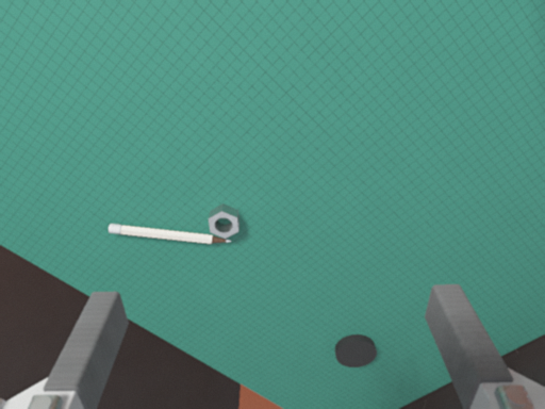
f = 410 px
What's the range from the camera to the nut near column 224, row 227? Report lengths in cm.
46.9 cm

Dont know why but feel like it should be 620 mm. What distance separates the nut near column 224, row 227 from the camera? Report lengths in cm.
46.9 cm

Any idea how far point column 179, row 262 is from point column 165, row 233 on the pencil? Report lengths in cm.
5.2 cm

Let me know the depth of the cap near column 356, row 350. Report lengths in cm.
57.7 cm

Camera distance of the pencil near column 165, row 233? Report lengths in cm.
47 cm

